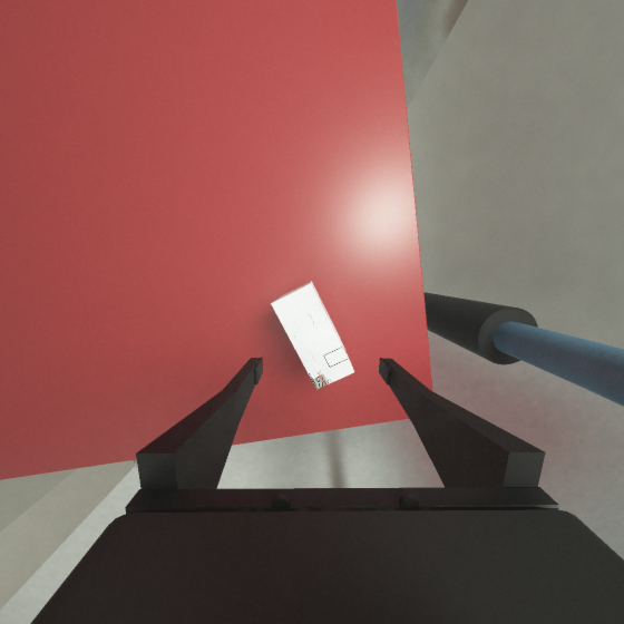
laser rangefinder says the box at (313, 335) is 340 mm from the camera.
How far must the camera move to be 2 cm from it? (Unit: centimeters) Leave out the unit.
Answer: 32
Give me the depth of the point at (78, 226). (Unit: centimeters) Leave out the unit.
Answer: 43.8
